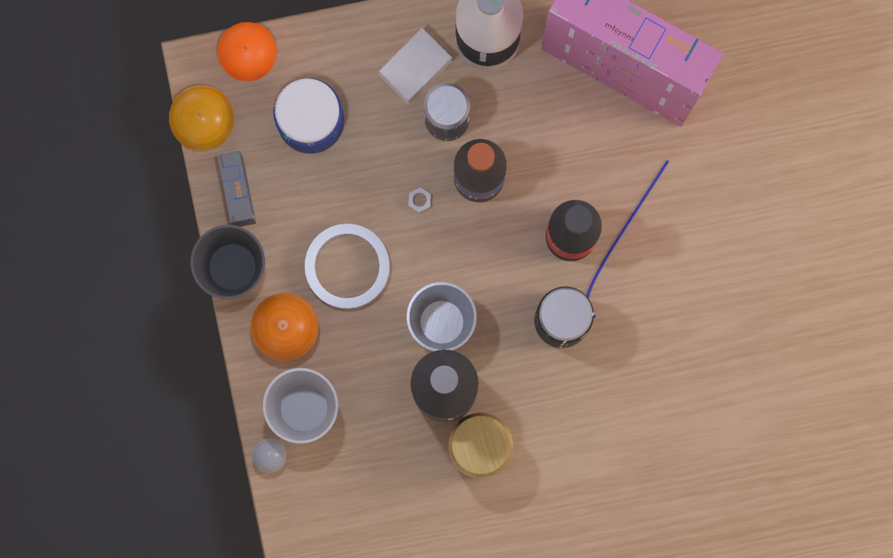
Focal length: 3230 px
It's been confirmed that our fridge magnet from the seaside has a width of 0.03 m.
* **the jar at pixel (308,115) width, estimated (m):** 0.08
